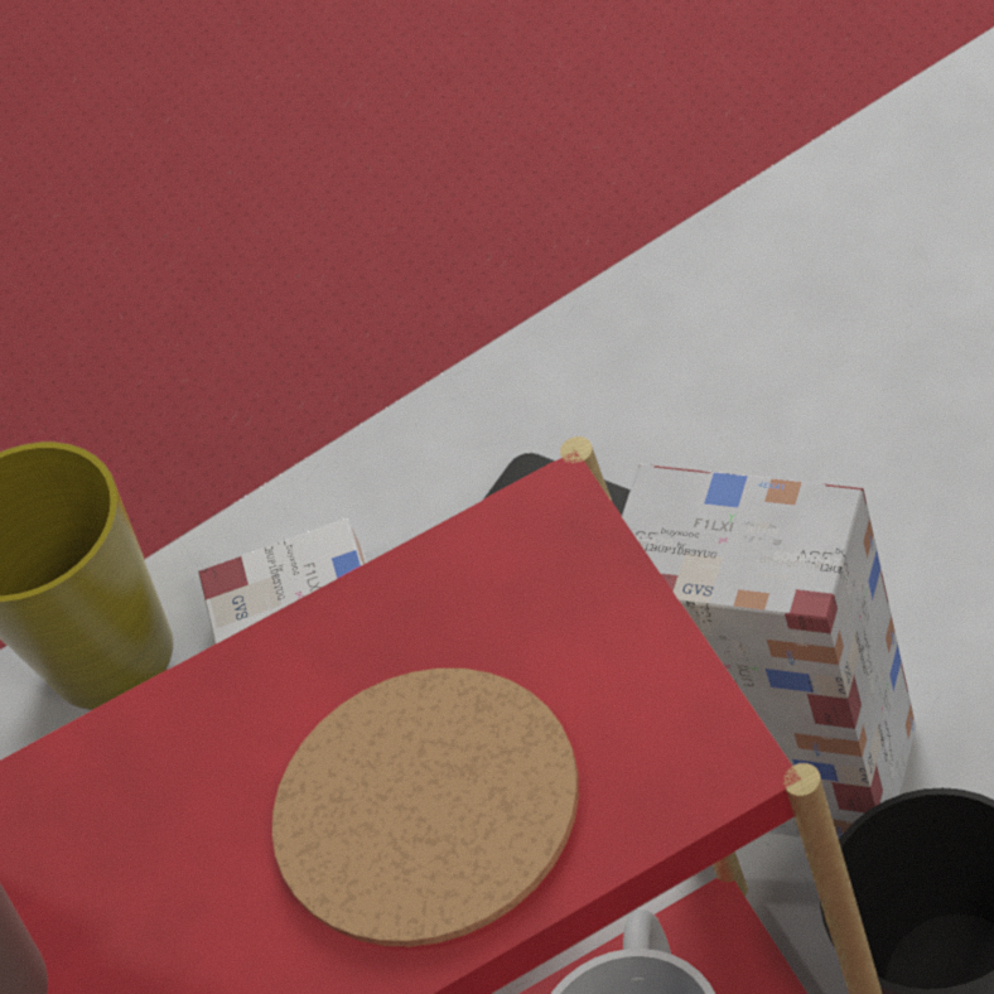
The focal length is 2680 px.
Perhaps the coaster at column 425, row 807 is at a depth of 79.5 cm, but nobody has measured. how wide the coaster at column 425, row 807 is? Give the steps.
Depth ~ 82.0 cm
Opposite edges: (294, 892), (558, 721)
Size in the image = sqrt((558 - 294)**2 + (892 - 721)**2) = 315 px
Actual size = depth * size in the image / focal length = 82.0 * 315 / 2680 = 9.6 cm
